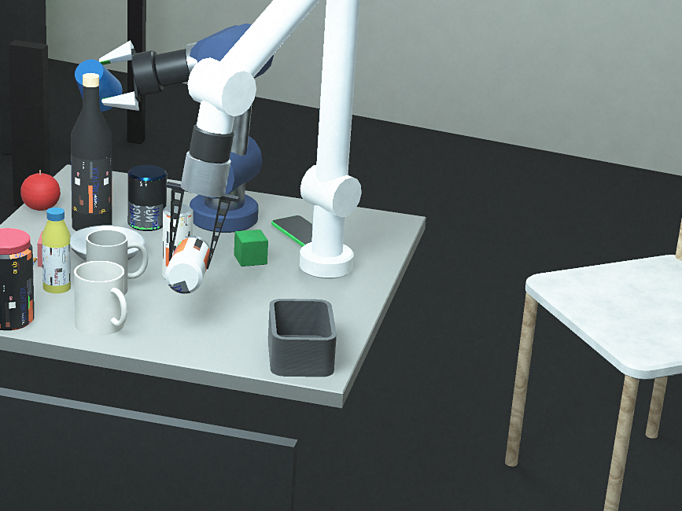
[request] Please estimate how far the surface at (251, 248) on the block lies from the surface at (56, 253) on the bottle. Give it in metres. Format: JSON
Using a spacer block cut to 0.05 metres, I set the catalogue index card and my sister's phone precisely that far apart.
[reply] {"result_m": 0.37}
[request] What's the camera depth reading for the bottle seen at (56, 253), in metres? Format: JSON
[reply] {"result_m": 2.67}
